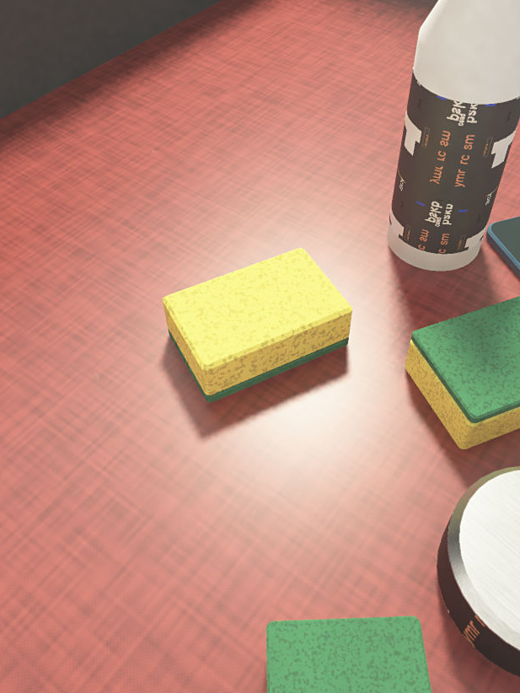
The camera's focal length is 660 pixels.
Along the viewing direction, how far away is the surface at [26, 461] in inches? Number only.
13.6
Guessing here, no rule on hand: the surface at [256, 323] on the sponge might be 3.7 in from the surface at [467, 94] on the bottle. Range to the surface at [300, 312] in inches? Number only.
14.3
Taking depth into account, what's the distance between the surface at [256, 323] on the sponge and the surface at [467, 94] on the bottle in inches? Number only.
6.3
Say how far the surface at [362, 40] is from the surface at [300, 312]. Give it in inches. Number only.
15.6
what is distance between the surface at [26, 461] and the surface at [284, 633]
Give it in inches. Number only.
6.4
